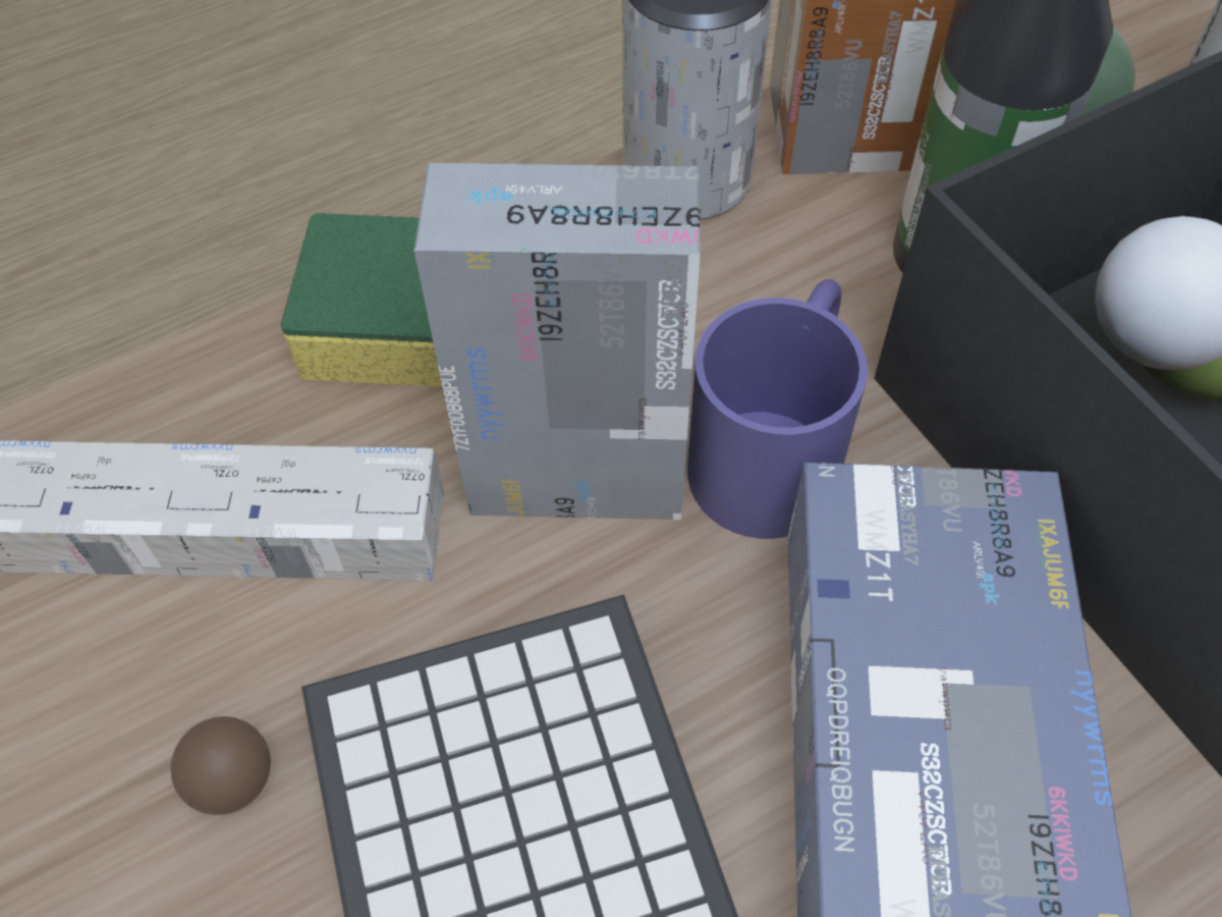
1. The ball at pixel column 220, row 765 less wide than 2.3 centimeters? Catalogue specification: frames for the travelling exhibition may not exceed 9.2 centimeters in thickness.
No
